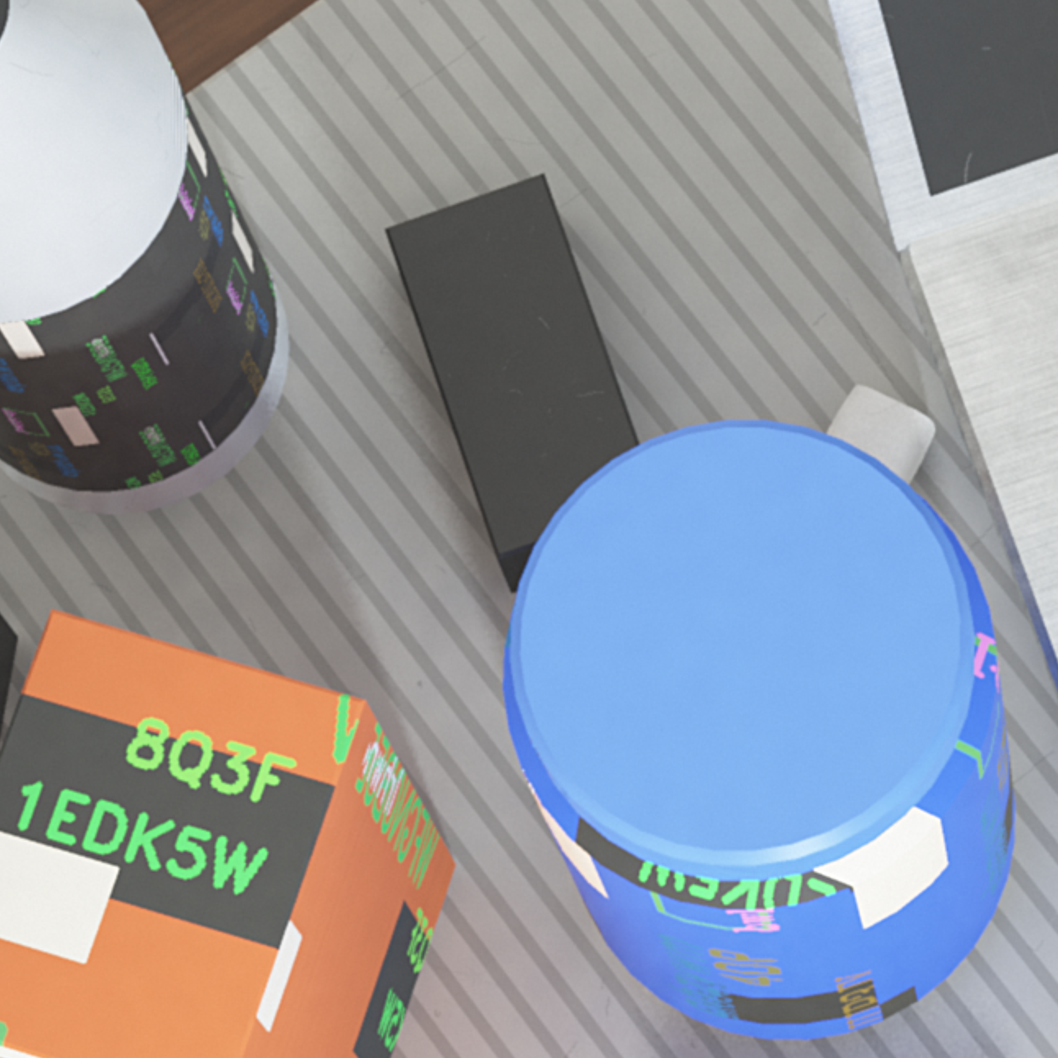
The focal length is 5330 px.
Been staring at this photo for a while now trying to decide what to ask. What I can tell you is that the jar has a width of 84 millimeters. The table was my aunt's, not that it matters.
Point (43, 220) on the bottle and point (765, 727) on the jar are 157 millimeters apart.
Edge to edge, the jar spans 84 millimeters.
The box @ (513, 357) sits 1046 millimeters from the camera.
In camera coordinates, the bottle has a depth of 936 millimeters.
